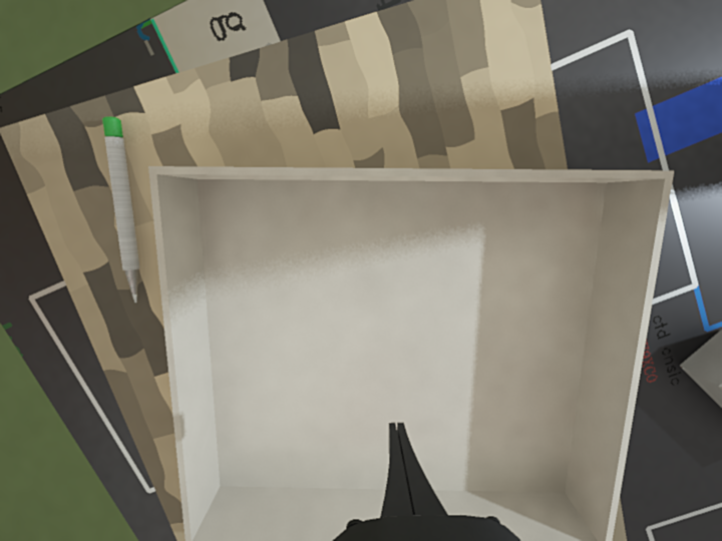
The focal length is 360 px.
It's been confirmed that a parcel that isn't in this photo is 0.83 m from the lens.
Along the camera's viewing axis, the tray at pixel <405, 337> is 0.24 m out.
